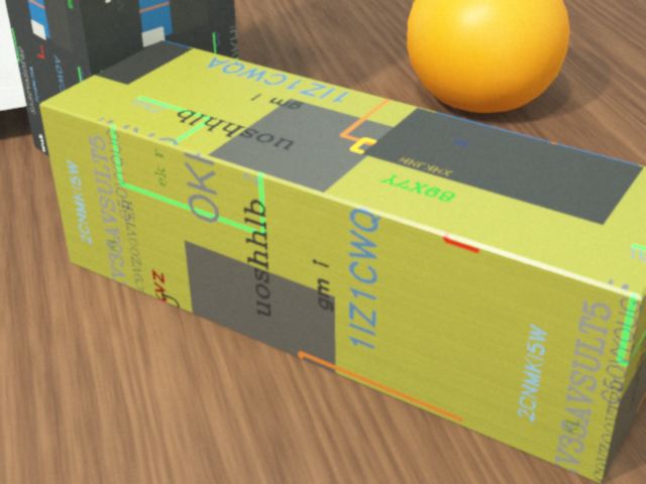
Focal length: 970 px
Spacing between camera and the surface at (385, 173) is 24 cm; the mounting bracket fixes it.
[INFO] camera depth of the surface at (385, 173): 24 cm
